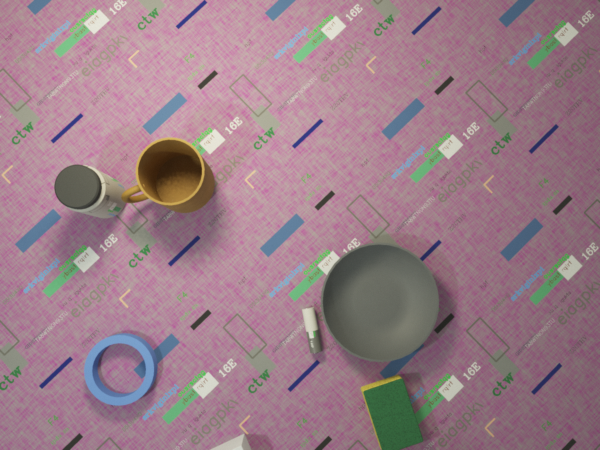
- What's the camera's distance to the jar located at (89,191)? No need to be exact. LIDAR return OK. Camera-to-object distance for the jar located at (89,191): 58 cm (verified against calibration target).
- 58 cm.
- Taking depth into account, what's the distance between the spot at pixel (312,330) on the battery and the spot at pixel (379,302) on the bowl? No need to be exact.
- 8 cm.
